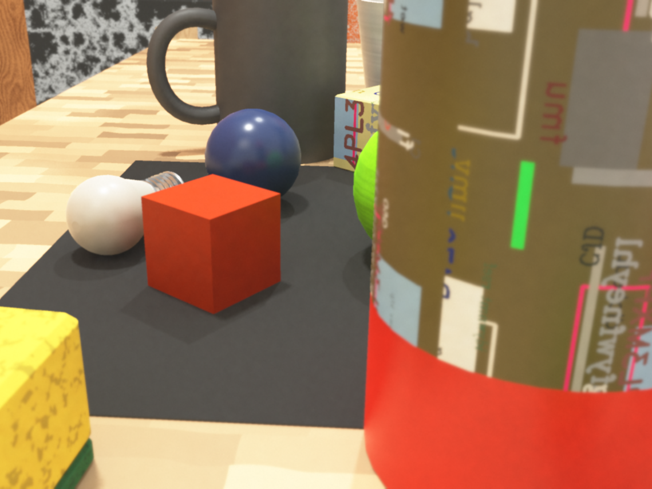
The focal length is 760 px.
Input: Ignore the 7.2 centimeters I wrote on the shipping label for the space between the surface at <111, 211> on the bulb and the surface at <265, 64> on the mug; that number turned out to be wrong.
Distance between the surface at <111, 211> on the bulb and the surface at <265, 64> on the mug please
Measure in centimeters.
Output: around 14.5 centimeters
